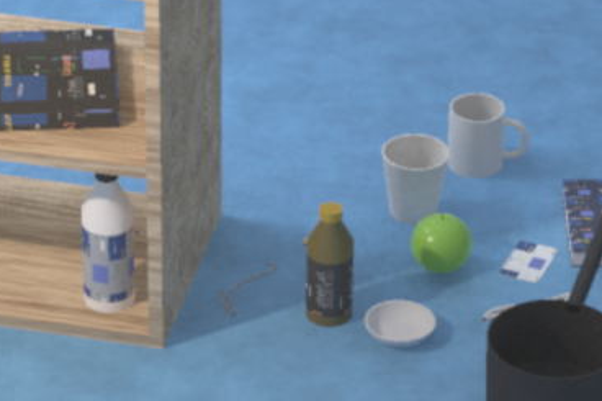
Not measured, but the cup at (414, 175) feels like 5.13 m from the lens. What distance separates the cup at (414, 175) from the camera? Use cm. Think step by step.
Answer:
True span ≈ 12.1 cm
Edge pixels: (415, 135), (415, 223)
Apparent span = 223 − 135 = 88 px
Focal length ≈ 3490 px
Distance = focal length × true span / apparent span = 3490 × 12.1 / 88 = 479.9 cm
